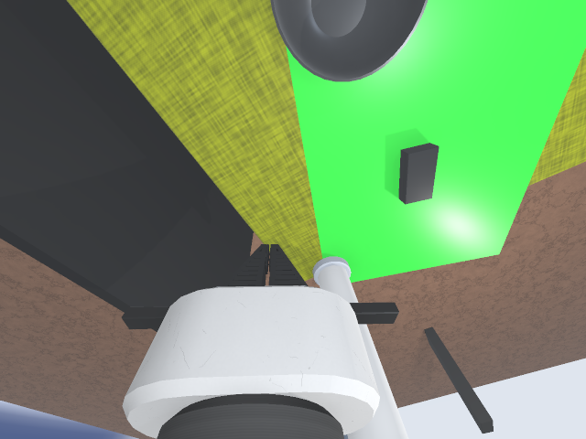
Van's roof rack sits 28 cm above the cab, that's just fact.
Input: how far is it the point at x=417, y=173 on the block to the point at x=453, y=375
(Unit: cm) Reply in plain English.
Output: Roughly 244.6 cm in a straight line.
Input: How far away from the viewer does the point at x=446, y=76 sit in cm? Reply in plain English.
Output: It's roughly 33 cm from the lens.
